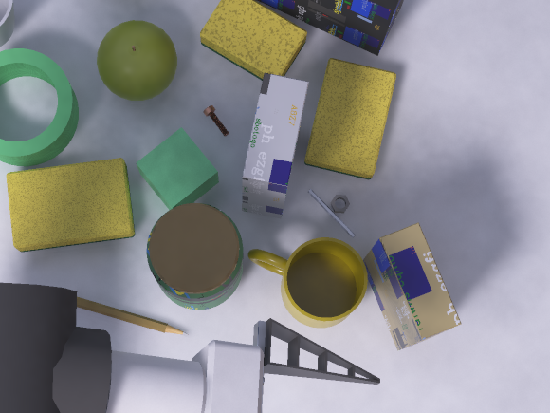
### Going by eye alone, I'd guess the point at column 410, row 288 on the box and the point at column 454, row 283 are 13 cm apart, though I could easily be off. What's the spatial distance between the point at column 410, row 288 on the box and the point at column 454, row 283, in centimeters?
18 cm

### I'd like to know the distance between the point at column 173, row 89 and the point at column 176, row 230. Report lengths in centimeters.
20.9 cm

